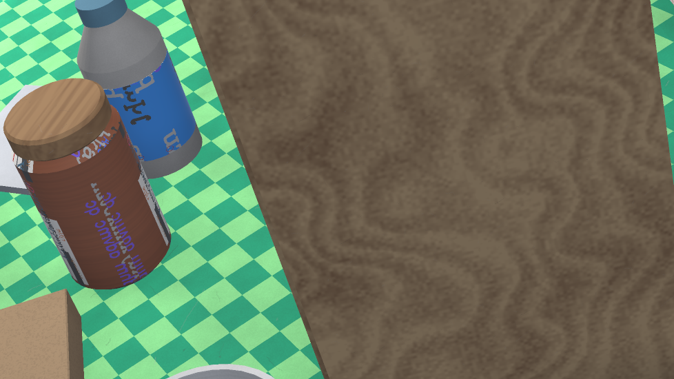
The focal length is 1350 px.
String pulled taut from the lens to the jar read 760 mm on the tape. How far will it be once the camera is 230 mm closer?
530 mm

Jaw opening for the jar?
about 64 mm

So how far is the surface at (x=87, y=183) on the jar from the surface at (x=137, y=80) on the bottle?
about 110 mm

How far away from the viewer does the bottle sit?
about 846 mm

